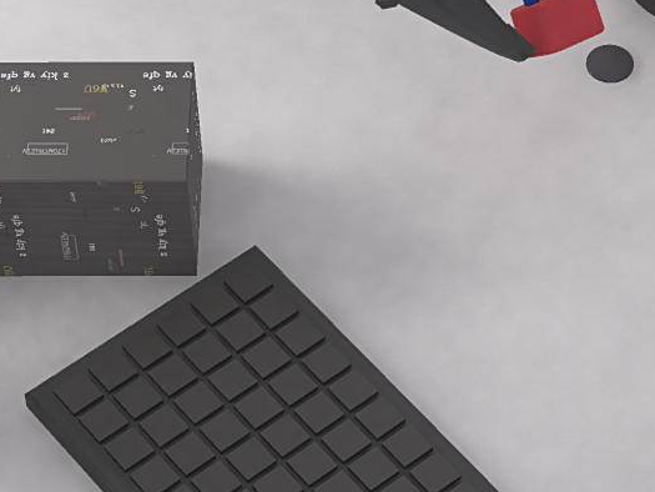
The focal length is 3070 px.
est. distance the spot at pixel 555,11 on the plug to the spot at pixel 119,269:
0.23 m
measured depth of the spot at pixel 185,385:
1.36 m
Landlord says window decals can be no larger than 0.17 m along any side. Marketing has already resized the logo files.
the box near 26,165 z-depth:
1.37 m
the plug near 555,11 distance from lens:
1.39 m
